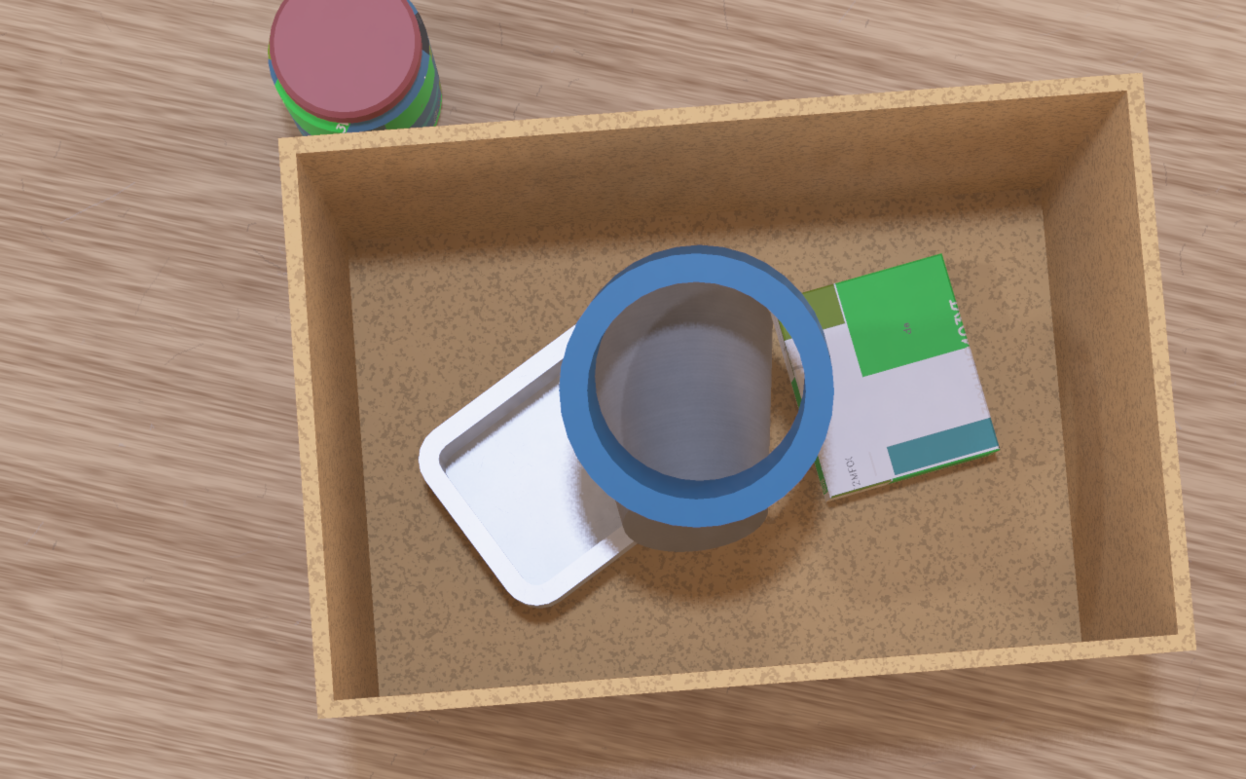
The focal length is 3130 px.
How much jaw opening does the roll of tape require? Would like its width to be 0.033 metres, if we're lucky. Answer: My estimate is 0.097 metres.
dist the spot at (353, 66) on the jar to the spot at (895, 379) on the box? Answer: Roughly 0.255 metres.
